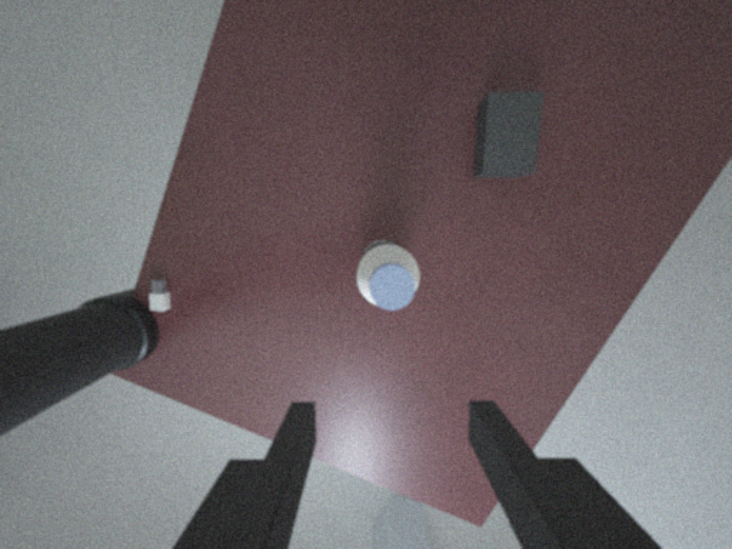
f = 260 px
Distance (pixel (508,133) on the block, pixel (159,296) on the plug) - 0.41 m
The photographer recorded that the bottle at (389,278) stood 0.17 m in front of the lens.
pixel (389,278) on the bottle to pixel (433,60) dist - 0.24 m
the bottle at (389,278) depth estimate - 0.17 m
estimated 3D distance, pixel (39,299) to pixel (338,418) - 1.79 m
